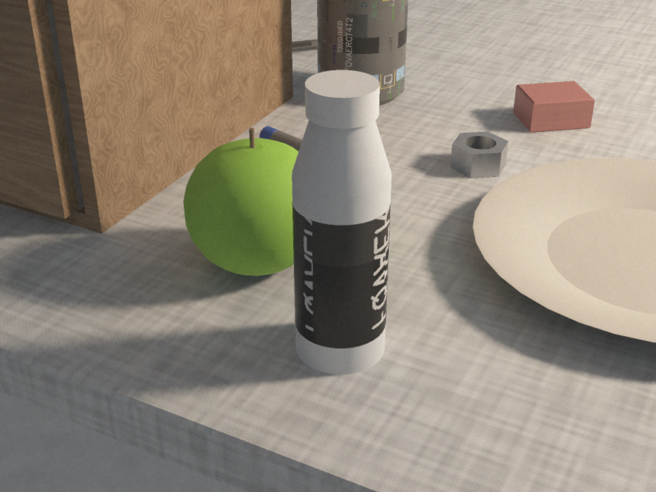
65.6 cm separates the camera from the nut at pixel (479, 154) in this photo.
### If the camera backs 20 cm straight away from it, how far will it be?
It works out to 85.6 cm.

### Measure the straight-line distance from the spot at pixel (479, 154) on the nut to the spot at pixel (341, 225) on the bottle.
Straight line: 25.1 cm.

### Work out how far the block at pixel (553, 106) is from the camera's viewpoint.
It's 72.2 cm away.

